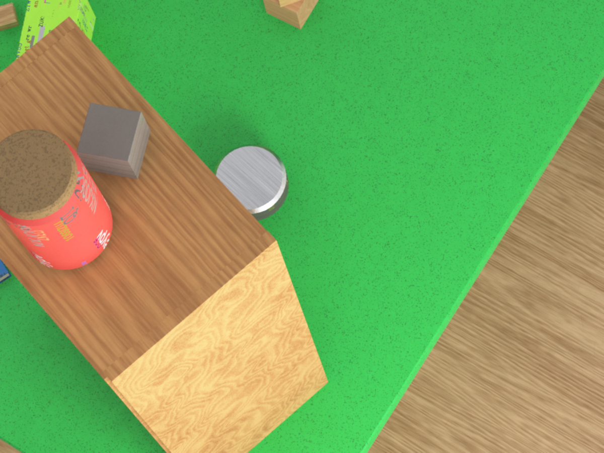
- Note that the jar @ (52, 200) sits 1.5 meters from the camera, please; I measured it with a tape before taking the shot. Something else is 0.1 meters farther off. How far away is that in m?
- 1.6 meters
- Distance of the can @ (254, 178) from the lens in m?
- 2.2 meters
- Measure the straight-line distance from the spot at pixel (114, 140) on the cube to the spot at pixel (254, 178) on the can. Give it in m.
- 0.6 meters
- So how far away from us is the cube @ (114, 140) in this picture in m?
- 1.6 meters
